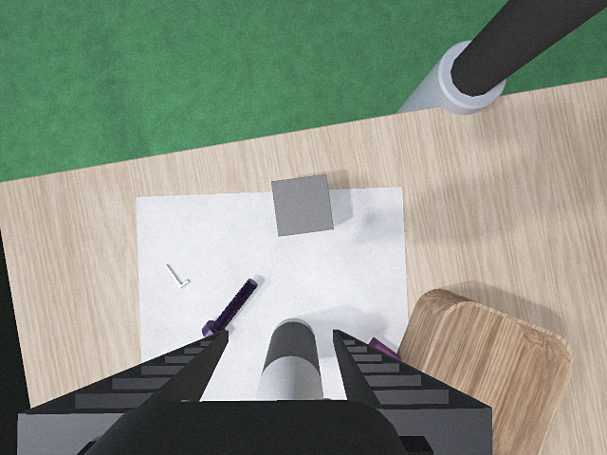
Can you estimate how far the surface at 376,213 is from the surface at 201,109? 120.9 centimeters
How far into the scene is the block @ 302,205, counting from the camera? 29.7 centimeters
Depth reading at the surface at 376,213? 36.1 centimeters
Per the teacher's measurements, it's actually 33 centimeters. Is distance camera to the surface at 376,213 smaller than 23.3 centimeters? nope
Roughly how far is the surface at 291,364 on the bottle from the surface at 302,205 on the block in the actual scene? 14.5 centimeters
